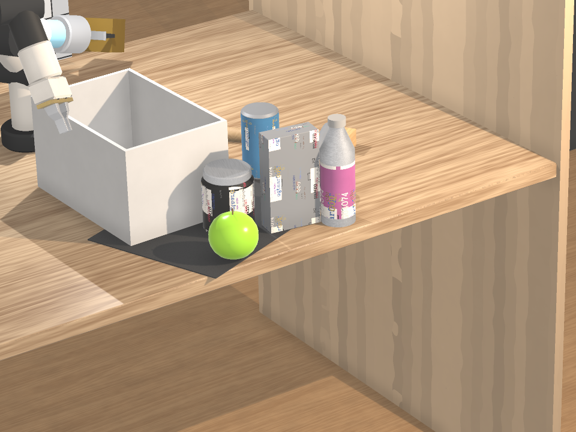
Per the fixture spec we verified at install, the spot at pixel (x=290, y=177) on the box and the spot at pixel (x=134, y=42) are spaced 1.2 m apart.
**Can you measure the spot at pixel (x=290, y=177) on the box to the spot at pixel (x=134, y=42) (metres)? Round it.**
1.2 m.

